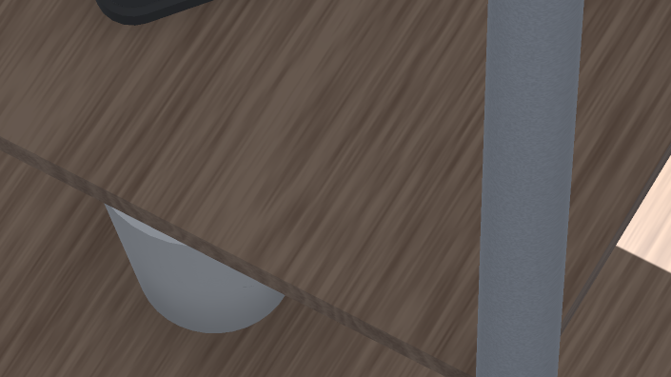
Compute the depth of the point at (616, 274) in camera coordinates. 4.8 ft.
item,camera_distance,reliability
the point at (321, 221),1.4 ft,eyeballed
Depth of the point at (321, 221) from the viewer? 4 ft.
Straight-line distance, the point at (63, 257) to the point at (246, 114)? 0.8 ft.
